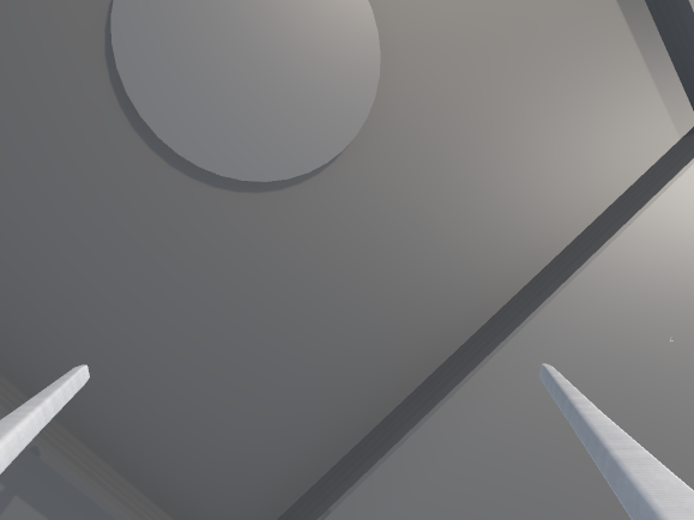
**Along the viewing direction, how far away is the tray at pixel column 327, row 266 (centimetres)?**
17.8cm

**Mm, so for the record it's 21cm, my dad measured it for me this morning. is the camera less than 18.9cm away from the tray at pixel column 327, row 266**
no

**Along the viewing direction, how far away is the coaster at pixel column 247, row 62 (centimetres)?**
18.3cm

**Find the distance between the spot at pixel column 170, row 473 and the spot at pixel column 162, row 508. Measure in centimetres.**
1.6cm

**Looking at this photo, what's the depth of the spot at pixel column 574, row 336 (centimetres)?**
26.2cm

